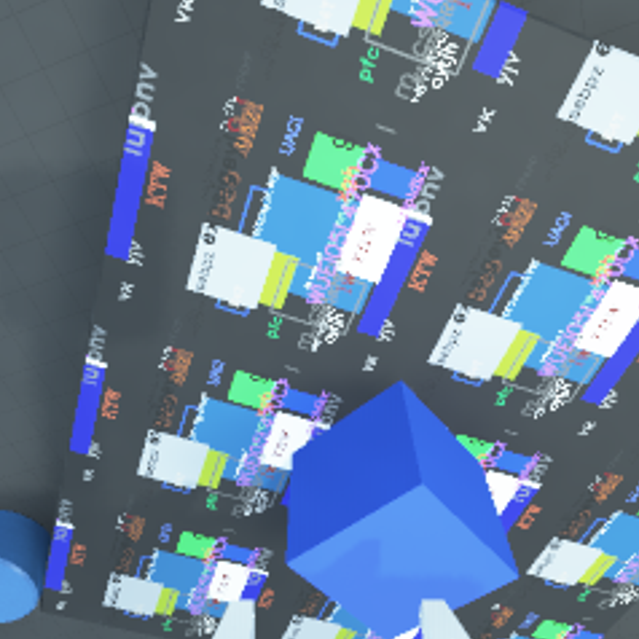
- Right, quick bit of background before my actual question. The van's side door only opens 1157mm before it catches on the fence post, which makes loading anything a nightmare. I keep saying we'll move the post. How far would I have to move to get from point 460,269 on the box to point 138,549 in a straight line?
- 147mm or so.
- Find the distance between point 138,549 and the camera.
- 213mm.
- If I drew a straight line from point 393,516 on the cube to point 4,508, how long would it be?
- 165mm or so.
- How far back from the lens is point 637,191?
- Estimated at 153mm.
